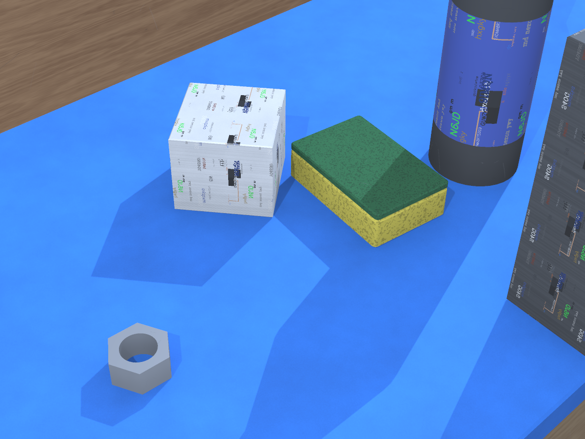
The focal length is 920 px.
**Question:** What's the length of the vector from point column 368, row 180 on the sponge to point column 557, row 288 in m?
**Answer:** 0.17 metres

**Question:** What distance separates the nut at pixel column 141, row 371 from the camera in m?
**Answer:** 0.577 metres

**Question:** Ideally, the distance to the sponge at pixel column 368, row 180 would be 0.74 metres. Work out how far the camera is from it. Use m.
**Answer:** 0.706 metres

